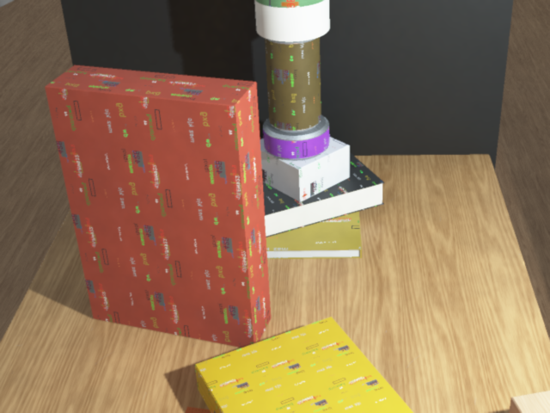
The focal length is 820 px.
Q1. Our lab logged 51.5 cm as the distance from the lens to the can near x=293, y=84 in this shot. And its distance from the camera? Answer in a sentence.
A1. The depth of the can near x=293, y=84 is 51.5 cm.

